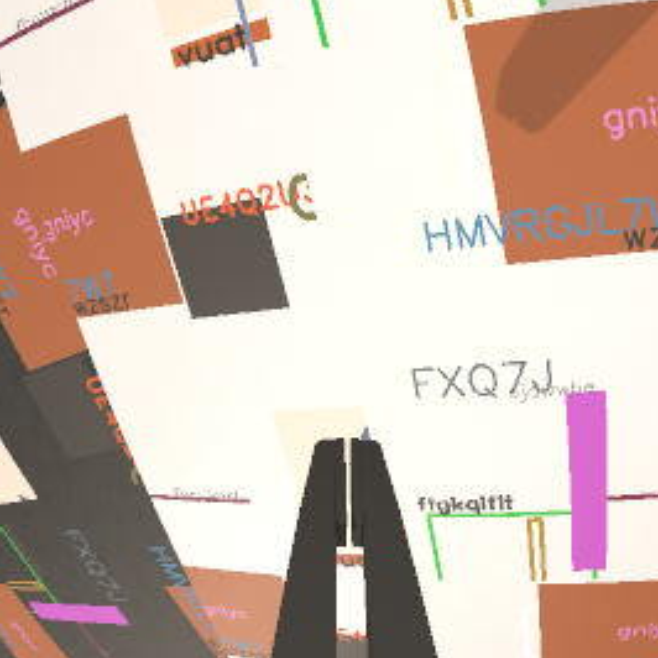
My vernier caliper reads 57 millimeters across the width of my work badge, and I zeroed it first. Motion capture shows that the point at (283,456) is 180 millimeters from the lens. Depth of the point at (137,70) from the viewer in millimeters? 144 millimeters
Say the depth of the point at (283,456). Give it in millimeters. 180 millimeters
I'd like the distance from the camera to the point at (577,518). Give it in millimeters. 158 millimeters
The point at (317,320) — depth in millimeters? 158 millimeters
